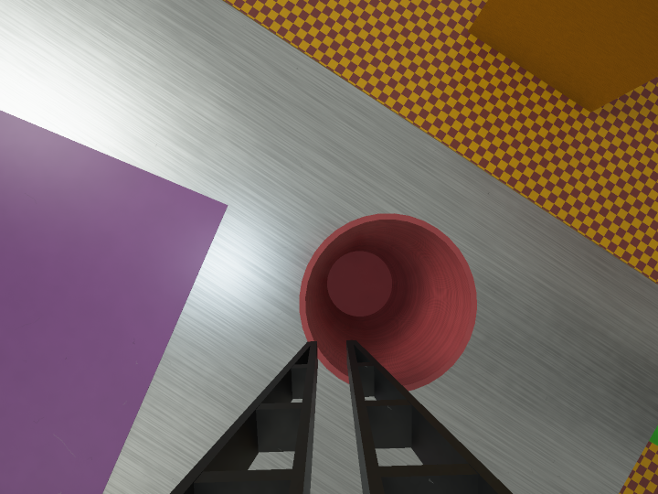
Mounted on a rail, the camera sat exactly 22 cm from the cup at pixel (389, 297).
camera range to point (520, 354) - 23 cm
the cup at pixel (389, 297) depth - 22 cm
